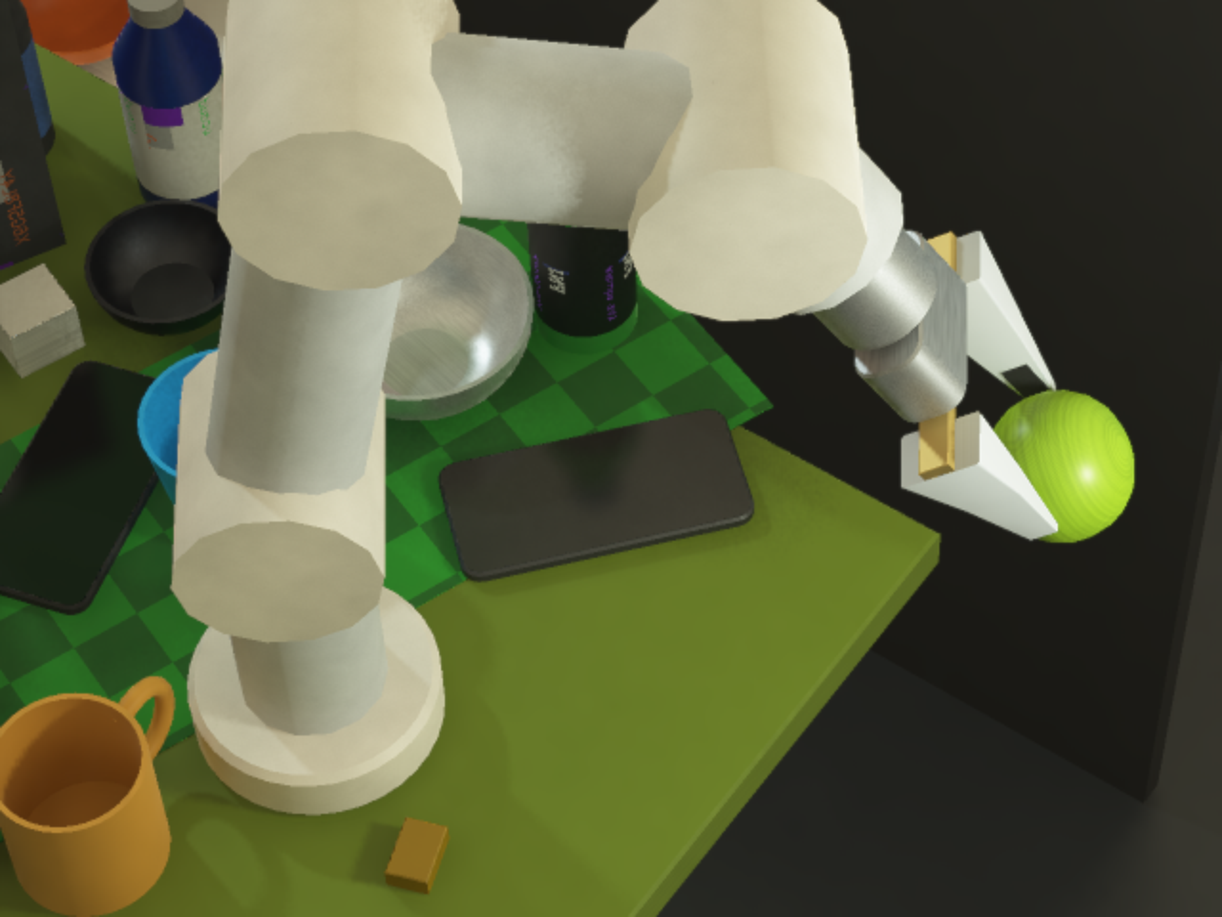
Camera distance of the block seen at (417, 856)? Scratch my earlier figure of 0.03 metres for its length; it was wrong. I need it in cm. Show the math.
True size ≈ 3.5 cm
Edges: (405, 887), (429, 822)
Size in pixels = √((429 - 405)² + (887 - 822)²) = 69 px
Focal length ≈ 3470 px
Distance = focal length · true size / size in pixels = 3470 · 3.5 / 69 = 176.0 cm
